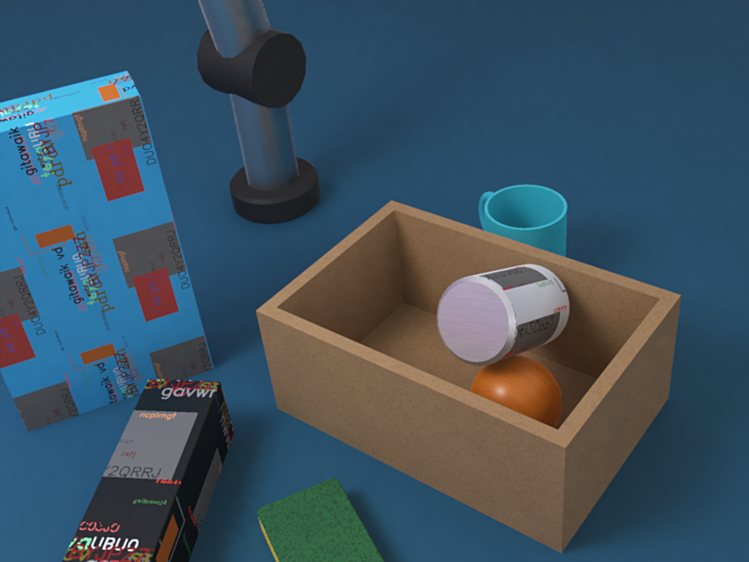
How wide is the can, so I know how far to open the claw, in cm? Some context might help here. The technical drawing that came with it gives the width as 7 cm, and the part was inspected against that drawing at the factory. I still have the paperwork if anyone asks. 7 cm.
